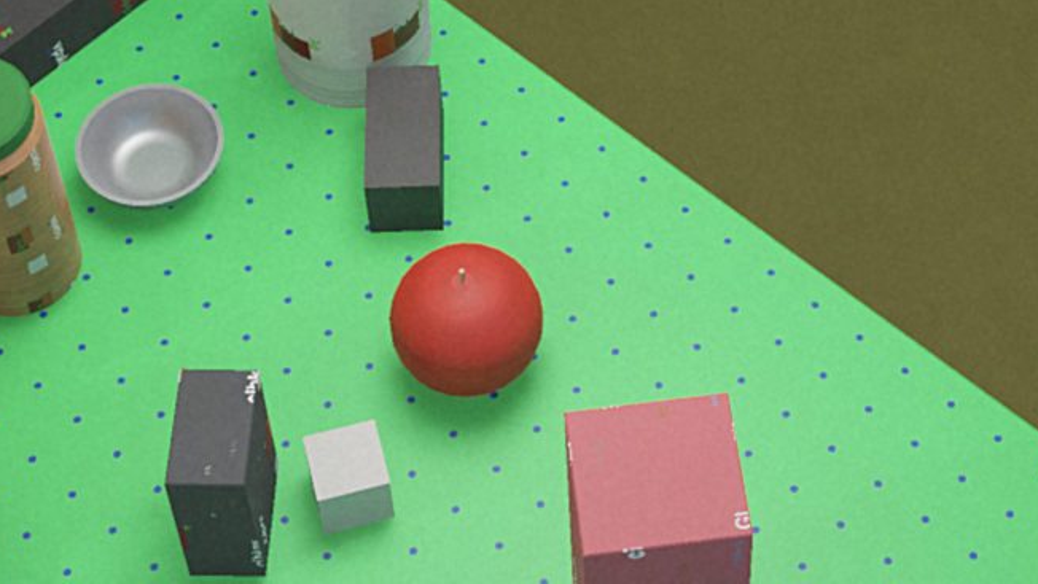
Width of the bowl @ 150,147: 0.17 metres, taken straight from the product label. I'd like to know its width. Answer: 0.17 metres.
